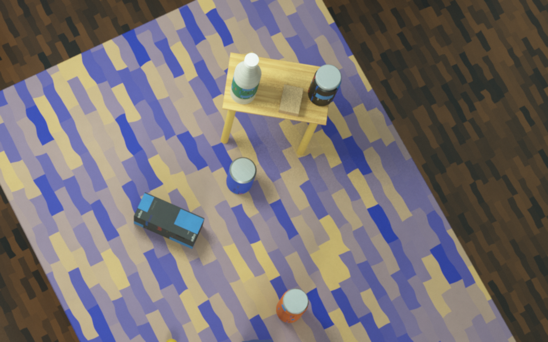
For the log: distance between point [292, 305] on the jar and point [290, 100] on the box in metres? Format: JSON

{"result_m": 0.48}

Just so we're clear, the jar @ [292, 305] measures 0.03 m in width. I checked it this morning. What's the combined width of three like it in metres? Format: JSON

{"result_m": 0.09}

